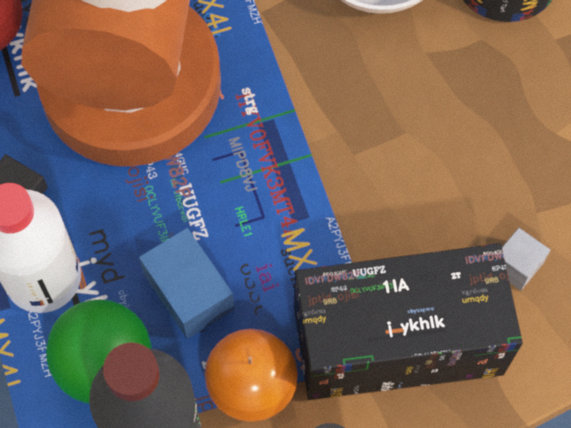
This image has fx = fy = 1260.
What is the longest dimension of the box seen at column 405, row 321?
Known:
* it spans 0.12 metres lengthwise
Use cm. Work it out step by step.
Actual size = 12.0 cm (as stated)
Answer: 12.0 cm
